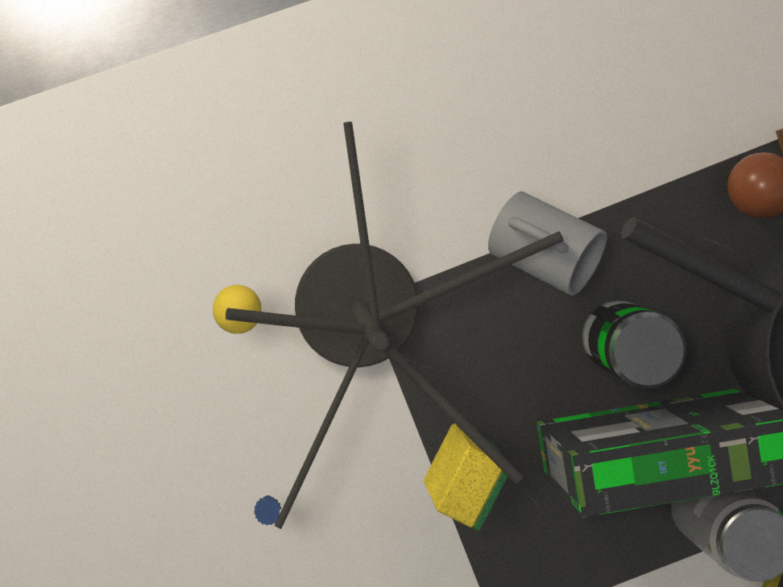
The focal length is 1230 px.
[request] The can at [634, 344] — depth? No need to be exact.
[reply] Looks like 118 cm.
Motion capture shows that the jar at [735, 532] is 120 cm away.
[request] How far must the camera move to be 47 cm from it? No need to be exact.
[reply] It works out to 73 cm.
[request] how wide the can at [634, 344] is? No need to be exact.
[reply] 7 cm
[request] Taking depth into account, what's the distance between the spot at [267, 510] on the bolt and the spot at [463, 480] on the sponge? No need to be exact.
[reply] 18 cm
